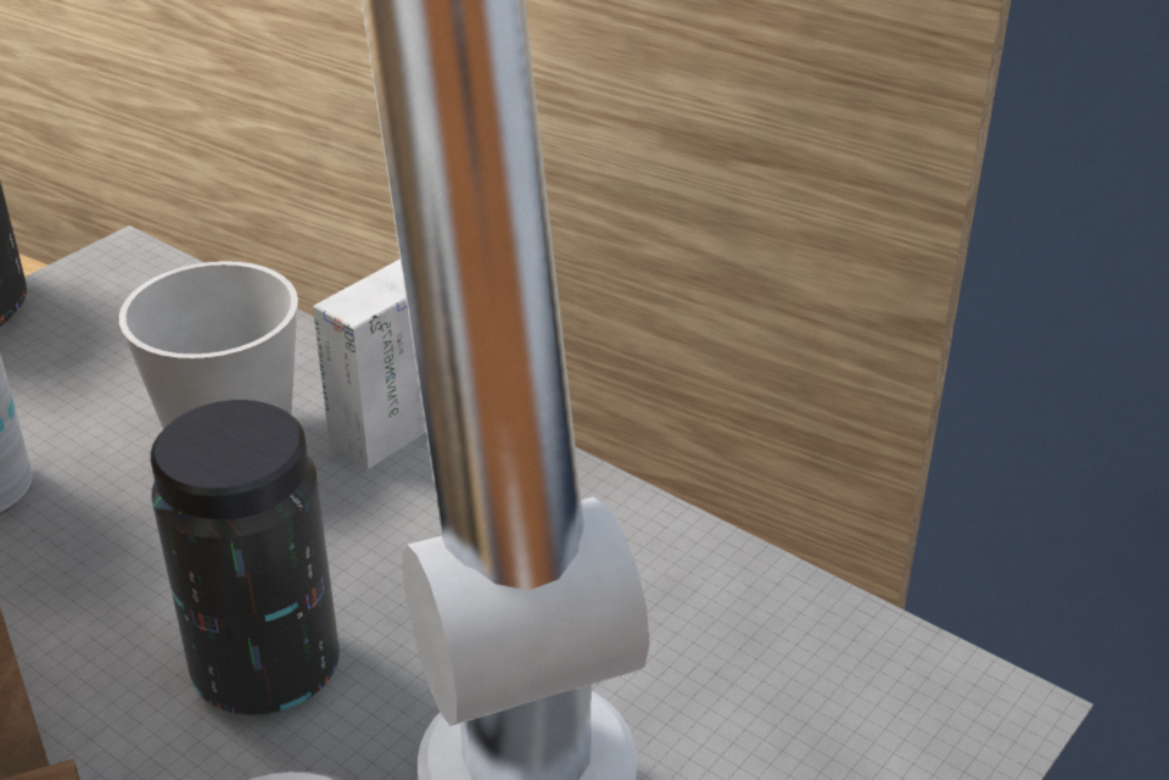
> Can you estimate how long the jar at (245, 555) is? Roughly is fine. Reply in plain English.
Roughly 0.13 m.
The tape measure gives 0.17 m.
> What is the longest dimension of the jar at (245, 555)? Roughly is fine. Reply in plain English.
0.17 m.
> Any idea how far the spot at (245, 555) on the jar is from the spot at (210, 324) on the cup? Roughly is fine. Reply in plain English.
0.3 m
